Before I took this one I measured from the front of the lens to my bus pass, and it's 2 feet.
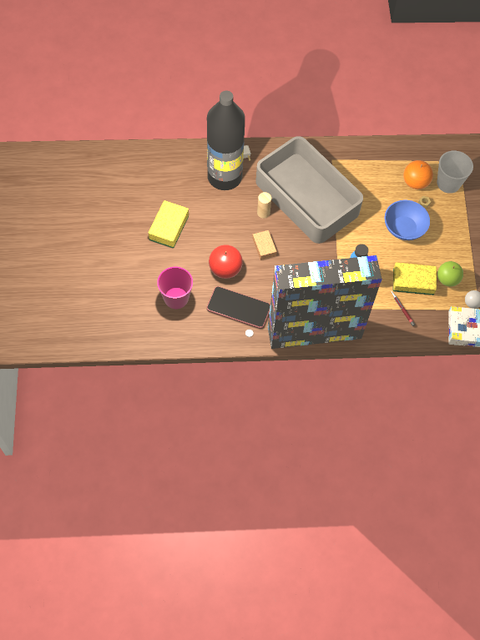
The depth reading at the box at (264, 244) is 7 feet.
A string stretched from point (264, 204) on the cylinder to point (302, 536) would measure 3 feet.
